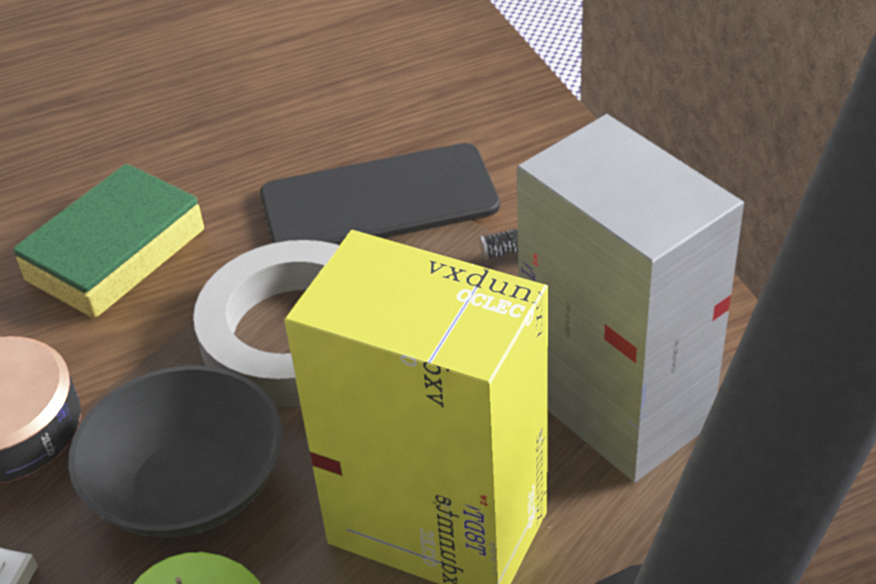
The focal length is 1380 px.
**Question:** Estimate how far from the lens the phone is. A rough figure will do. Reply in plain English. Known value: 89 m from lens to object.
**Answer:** It looks closer to 89 centimeters, so I'd double-check that 89 m.

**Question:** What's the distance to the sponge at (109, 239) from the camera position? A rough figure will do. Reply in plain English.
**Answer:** The depth is 85 centimeters.

